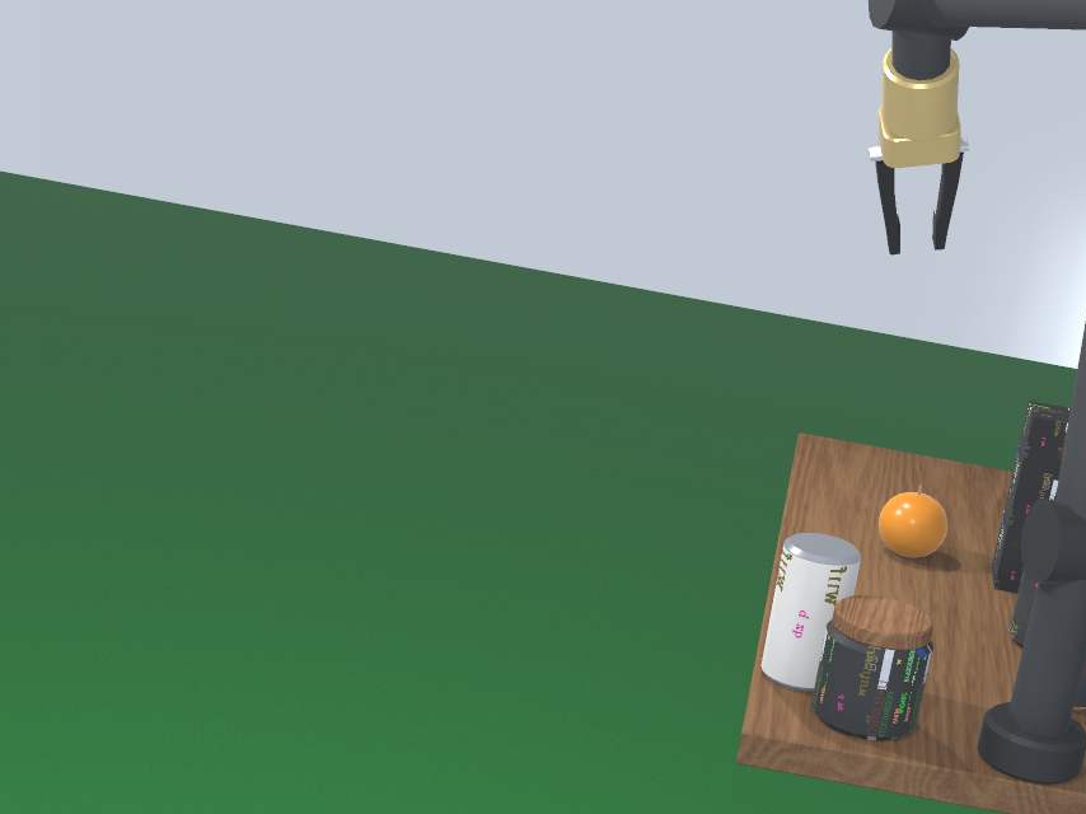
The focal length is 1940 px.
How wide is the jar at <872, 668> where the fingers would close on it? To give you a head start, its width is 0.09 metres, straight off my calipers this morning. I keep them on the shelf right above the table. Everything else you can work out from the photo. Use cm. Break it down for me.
Real size = 9.0 cm (from the question)
So the width is 9.0 cm.
